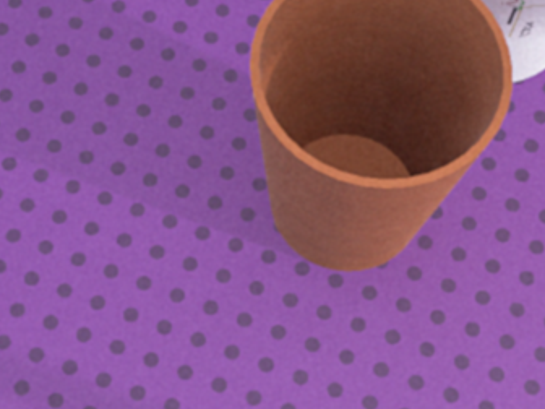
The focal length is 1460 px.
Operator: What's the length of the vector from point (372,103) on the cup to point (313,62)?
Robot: About 1.6 in
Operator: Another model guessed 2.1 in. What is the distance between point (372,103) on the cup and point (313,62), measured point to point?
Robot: About 1.6 in
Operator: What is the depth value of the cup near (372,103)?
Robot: About 22.6 in
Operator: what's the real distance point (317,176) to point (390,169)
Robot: About 4.8 in
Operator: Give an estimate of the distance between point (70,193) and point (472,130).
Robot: About 6.6 in
